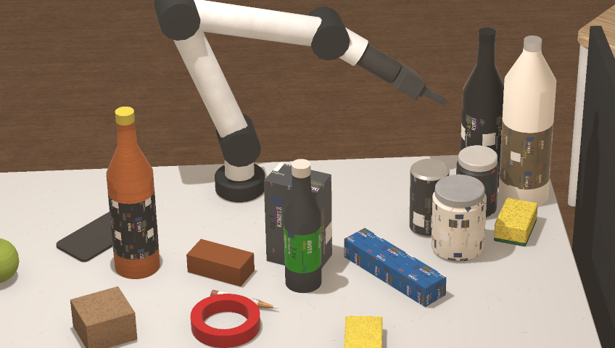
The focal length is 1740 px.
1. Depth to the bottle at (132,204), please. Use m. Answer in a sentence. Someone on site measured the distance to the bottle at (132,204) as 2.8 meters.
The bottle at (132,204) has a depth from the camera of 2.8 meters.
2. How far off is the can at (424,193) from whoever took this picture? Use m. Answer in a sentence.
The can at (424,193) has a depth from the camera of 2.92 meters.
